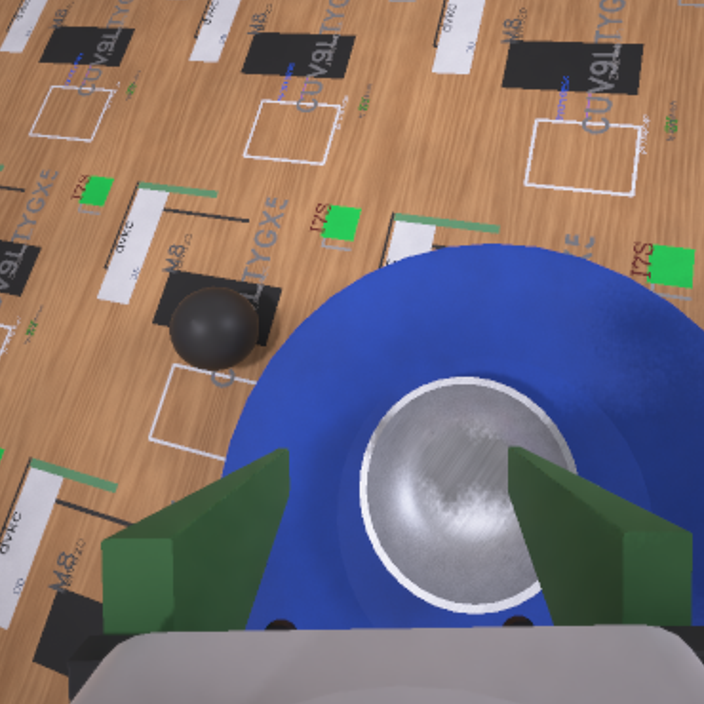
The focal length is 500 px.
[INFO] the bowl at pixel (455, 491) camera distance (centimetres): 23.2
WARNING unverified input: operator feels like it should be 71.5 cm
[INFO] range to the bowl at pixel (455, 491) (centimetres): 23.2
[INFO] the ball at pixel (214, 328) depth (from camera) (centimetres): 24.7
